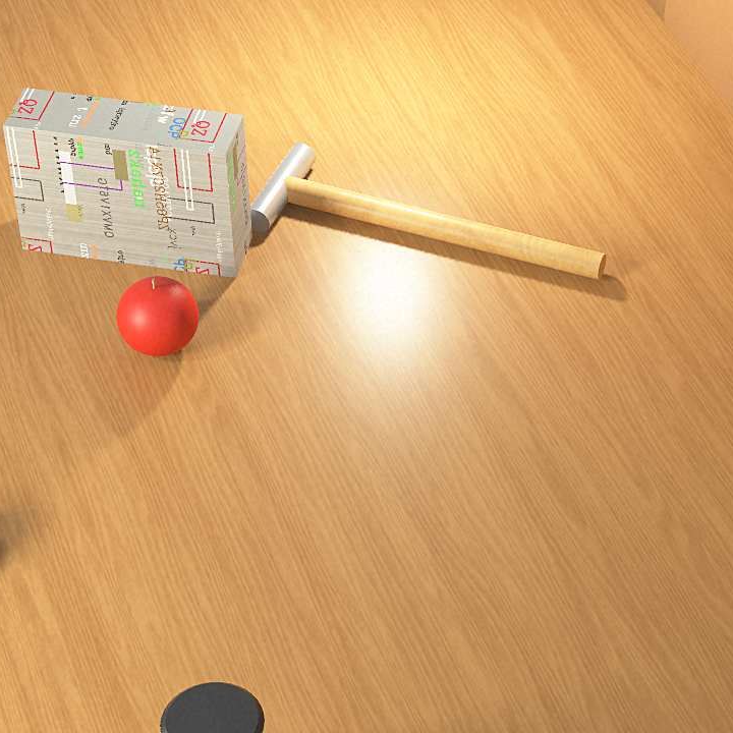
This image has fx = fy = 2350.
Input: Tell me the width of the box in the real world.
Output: 0.22 m.
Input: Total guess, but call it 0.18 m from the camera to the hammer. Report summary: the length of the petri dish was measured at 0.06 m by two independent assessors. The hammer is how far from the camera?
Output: 2.22 m.
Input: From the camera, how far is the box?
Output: 2.13 m.
